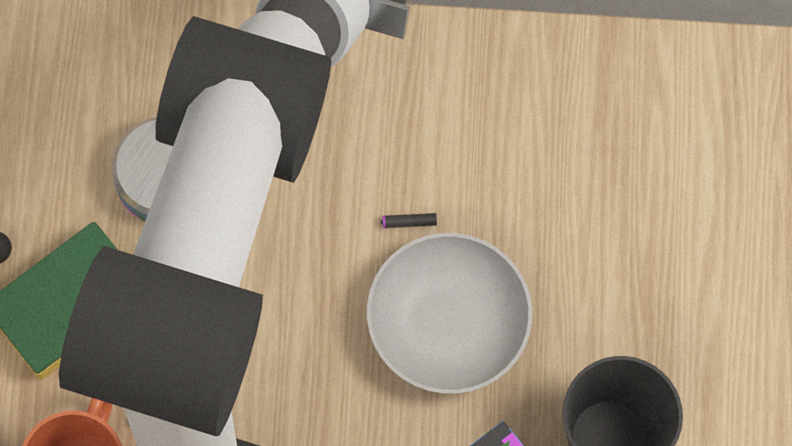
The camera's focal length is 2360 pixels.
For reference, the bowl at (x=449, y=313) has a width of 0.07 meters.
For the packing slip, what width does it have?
0.07 meters.

